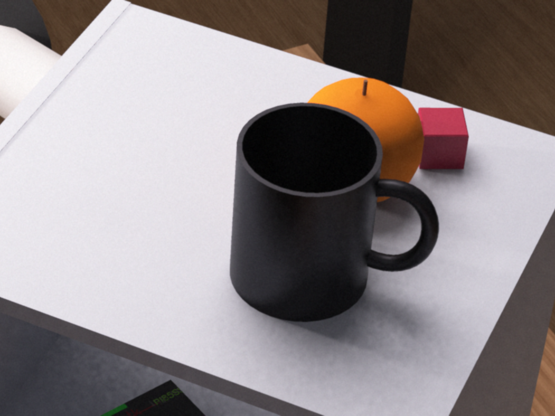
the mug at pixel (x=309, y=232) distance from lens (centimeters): 105
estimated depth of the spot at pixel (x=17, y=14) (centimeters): 172.2
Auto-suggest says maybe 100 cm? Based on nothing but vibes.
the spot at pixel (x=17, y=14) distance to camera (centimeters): 172.2
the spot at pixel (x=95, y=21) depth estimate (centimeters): 129.5
